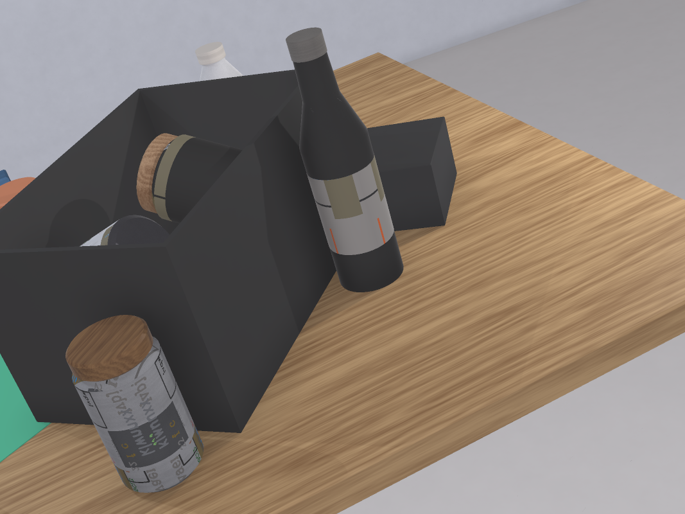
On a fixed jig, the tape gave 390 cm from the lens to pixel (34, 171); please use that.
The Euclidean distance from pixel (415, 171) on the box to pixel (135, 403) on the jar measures 40 cm.
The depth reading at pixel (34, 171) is 390 cm.
